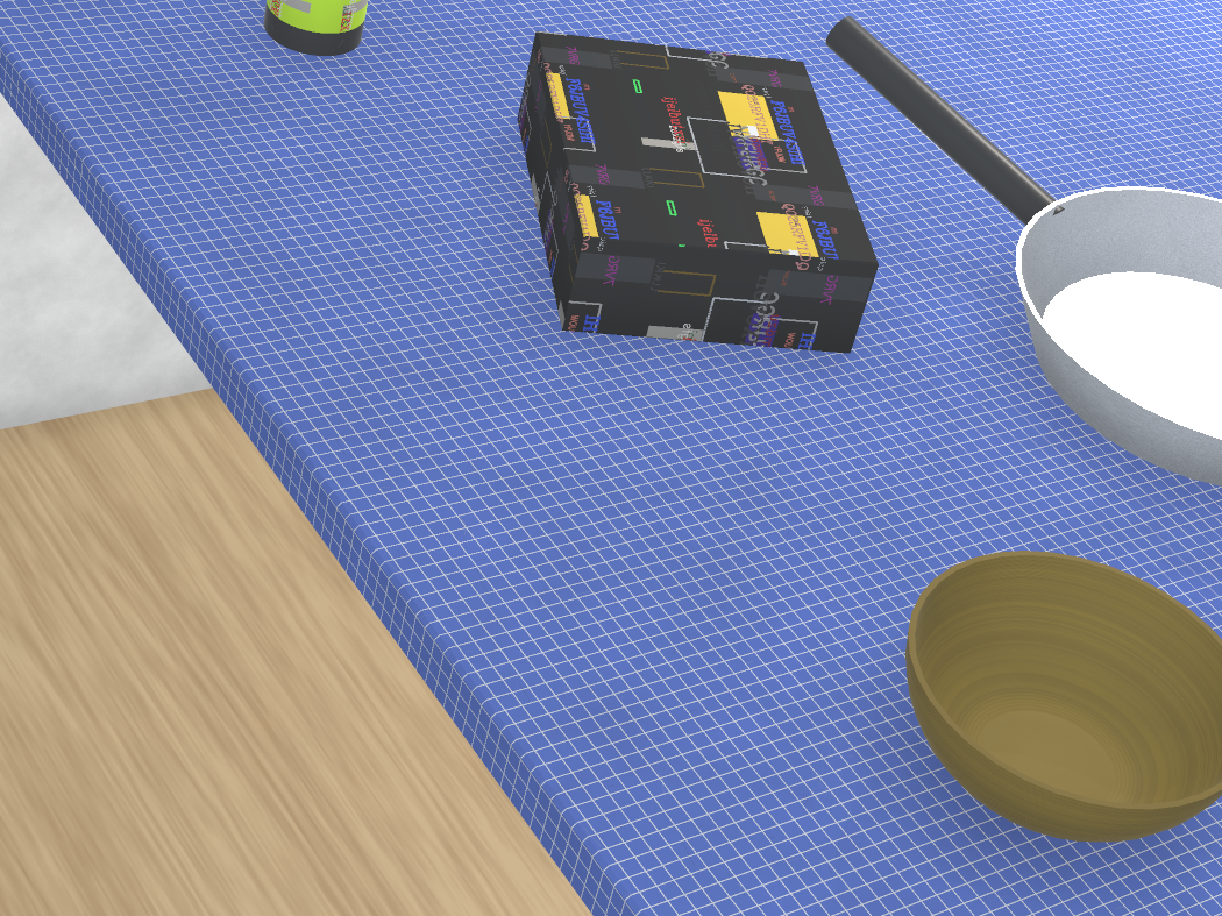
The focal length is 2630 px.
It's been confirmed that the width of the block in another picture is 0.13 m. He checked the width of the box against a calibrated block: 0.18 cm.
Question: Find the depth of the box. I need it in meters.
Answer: Roughly 1.35 m.

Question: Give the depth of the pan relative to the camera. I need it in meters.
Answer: Somewhere near 1.49 m.

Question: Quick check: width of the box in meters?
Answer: Roughly 0.18 m. The 0.18 cm figure must have the wrong number or unit.

